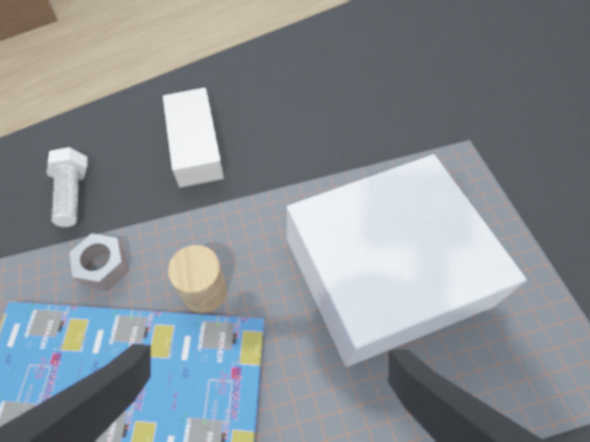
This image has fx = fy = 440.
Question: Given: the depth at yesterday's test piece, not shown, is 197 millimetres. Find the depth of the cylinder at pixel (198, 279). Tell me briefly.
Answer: Somewhere near 305 millimetres.

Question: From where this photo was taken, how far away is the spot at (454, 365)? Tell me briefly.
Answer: Around 326 millimetres.

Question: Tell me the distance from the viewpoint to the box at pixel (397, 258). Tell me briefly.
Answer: Approximately 305 millimetres.

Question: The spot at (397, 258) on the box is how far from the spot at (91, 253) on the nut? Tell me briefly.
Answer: About 242 millimetres.

